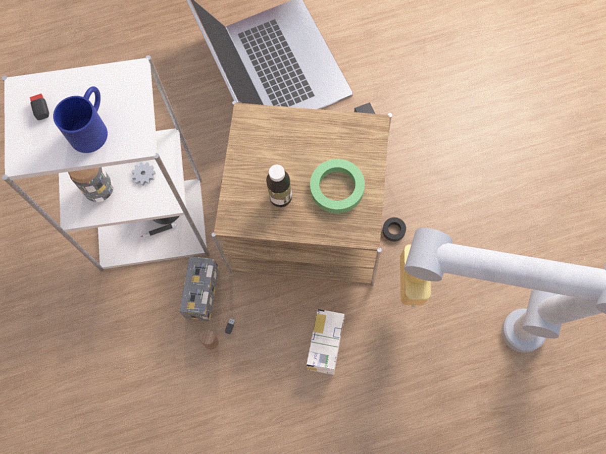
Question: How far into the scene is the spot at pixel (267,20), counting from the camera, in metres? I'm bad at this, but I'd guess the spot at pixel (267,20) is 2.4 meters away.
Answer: 2.01 meters.

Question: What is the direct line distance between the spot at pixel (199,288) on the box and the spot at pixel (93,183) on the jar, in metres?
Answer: 0.38 meters.

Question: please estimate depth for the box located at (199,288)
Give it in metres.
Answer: 1.7 meters.

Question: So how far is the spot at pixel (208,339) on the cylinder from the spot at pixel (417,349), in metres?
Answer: 0.48 meters.

